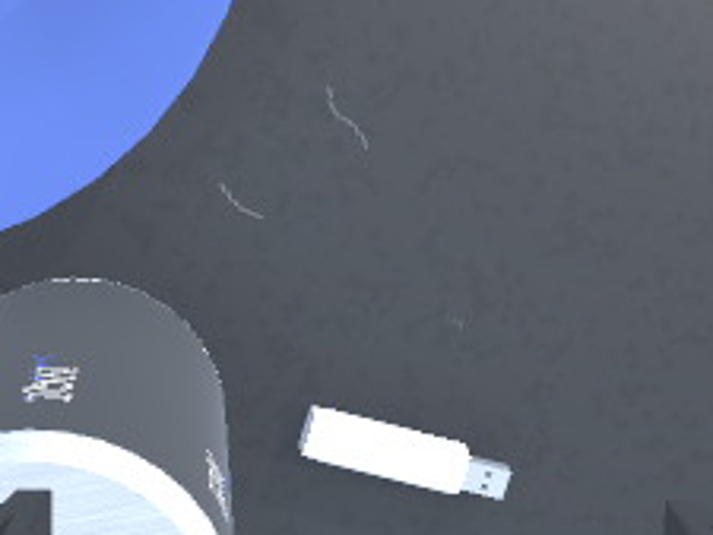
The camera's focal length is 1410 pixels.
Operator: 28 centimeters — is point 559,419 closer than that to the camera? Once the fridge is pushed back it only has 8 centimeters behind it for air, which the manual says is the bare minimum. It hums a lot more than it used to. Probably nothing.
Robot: No.
